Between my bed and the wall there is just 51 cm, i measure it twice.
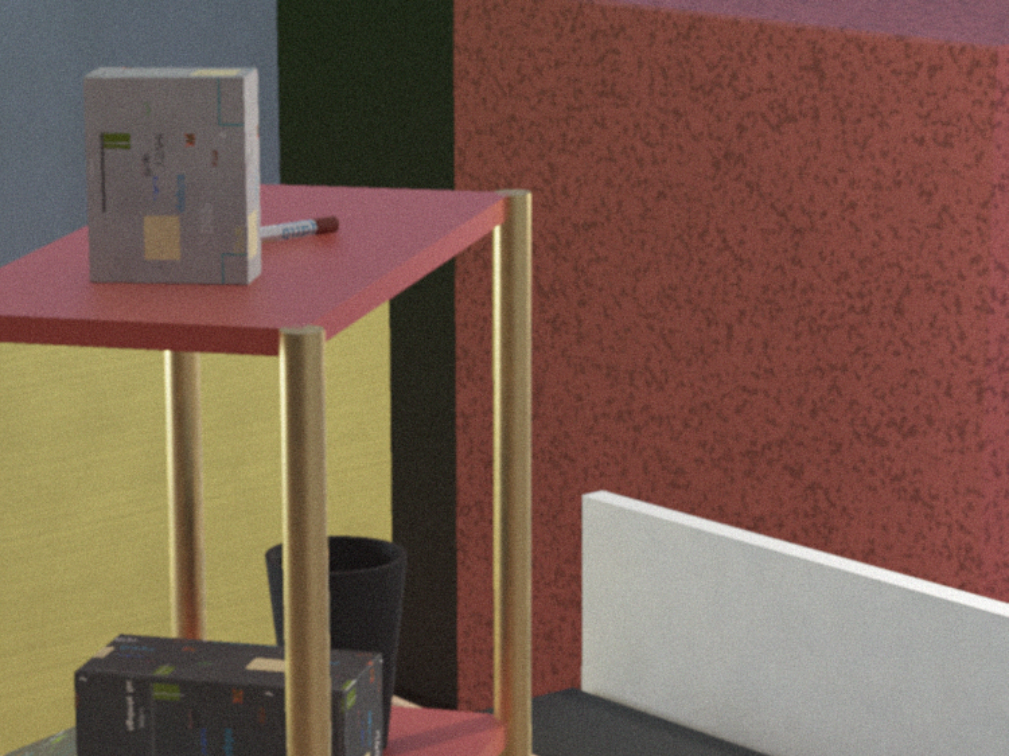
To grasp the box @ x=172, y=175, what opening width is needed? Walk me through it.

Depth ≈ 155.5 cm
Edge pixels: (86, 177), (259, 174)
Size in the image = √((259 - 86)² + (177 - 174)²) = 173 px
Focal length ≈ 3610 px
True size = depth · size in the image / focal length = 155.5 · 173 / 3610 = 7.5 cm
